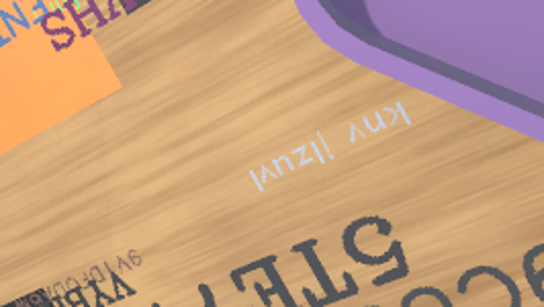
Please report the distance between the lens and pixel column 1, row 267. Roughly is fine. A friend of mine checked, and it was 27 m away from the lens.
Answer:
It looks closer to 27 cm, so I'd double-check that 27 m.
